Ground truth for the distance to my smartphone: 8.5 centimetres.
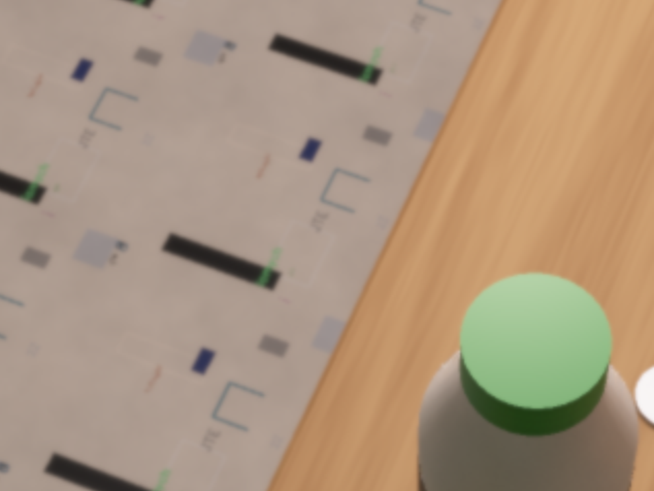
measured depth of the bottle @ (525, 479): 48 centimetres
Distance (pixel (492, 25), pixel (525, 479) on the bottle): 21.6 centimetres
